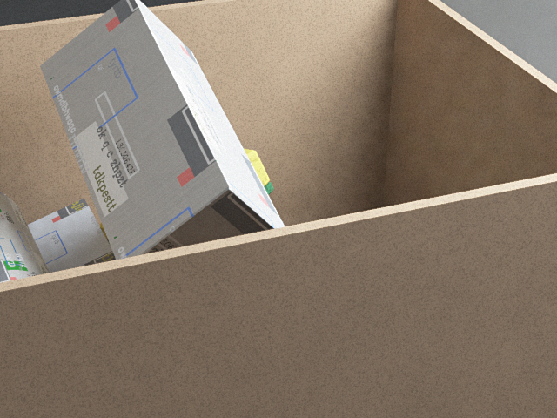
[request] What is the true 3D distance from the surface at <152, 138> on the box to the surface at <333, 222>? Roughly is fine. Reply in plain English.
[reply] I get 0.13 metres.
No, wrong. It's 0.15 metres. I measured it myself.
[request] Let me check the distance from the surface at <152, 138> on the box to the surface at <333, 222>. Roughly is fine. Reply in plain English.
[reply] 0.15 metres
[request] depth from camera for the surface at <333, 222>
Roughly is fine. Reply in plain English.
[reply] It's 0.73 metres away.
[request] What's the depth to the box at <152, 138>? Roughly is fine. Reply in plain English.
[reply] Depth: 0.81 metres.
